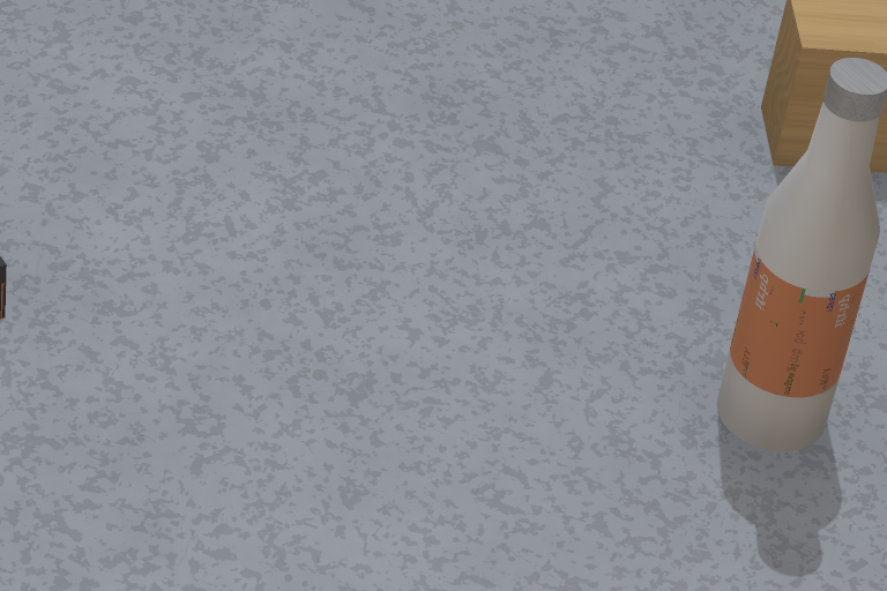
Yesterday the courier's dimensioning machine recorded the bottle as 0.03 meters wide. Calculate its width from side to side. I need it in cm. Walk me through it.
Actual span = 3.0 cm, as given
Answer: 3.0 cm
